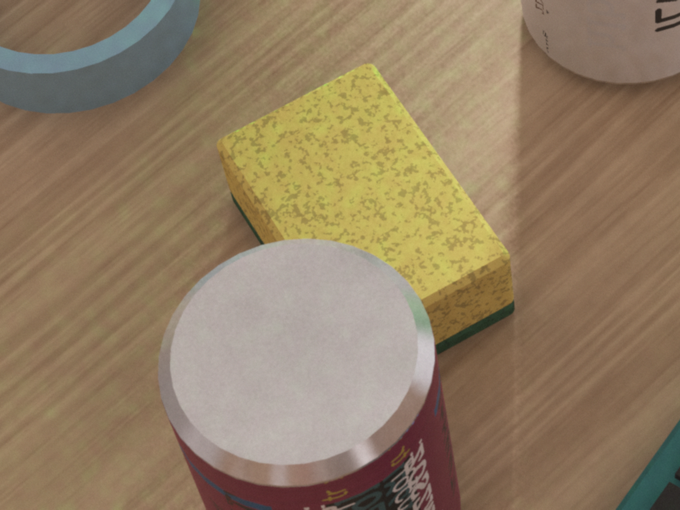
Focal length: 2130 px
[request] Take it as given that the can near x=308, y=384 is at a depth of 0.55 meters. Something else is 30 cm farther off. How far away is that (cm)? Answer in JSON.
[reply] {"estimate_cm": 85}
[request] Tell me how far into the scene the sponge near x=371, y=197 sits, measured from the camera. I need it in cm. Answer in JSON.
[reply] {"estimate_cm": 66.5}
